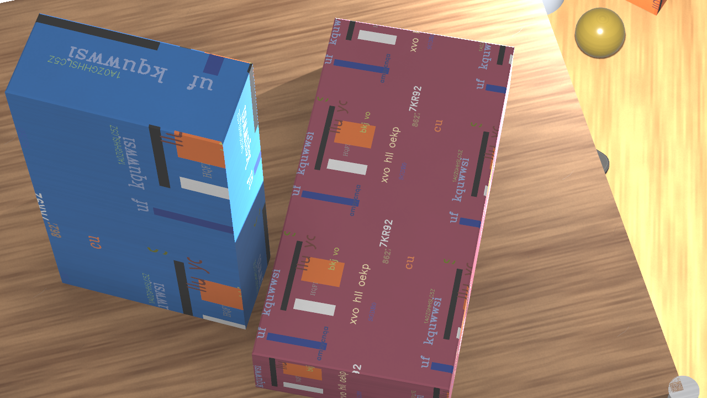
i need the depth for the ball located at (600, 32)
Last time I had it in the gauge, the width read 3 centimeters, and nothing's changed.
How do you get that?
True size = 3.0 cm (from the question)
Edges: (575, 32), (624, 32)
Size in pixels = 624 - 575 = 49 px
Focal length ~ 1920 px
Distance from the camera = focal length * true size / size in pixels = 1920 * 3.0 / 49 = 117.6 cm
